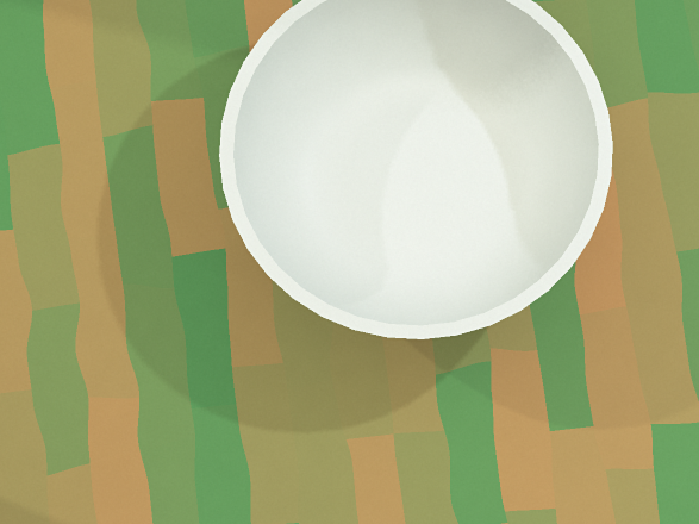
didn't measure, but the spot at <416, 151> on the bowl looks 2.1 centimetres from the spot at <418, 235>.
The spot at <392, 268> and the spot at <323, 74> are 4.5 centimetres apart.
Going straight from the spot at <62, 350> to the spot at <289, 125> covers 6.9 centimetres.
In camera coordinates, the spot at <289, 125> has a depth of 98 centimetres.
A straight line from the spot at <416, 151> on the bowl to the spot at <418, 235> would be 1.9 centimetres long.
